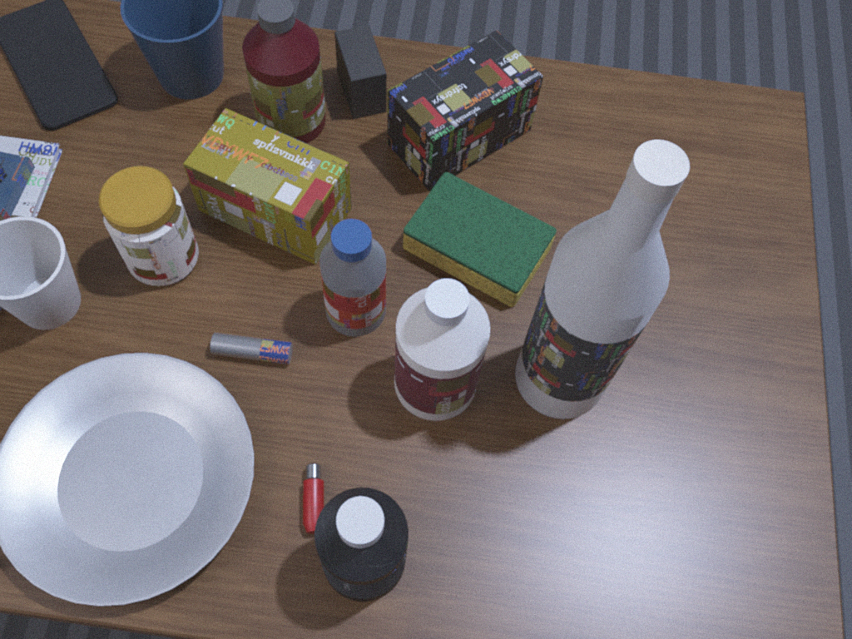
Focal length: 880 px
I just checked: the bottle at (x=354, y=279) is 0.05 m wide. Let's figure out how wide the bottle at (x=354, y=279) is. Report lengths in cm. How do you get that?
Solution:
Physical size = 5.0 cm (given)
There's nothing to calculate: the width is 5.0 cm.
